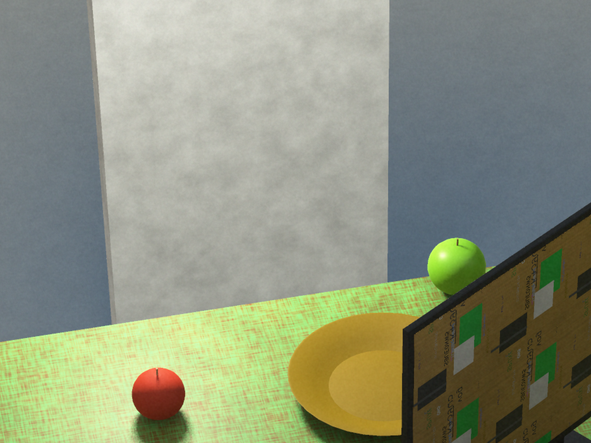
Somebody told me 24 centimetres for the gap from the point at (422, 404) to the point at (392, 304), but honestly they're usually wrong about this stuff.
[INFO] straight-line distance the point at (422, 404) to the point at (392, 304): 62 centimetres
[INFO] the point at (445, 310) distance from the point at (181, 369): 64 centimetres
